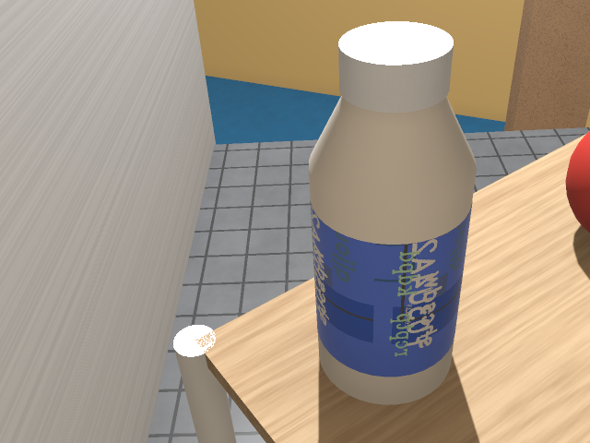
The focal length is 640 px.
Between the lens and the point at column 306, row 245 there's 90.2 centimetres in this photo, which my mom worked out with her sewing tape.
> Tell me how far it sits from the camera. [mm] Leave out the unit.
902
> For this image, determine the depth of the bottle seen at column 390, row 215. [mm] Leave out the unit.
198
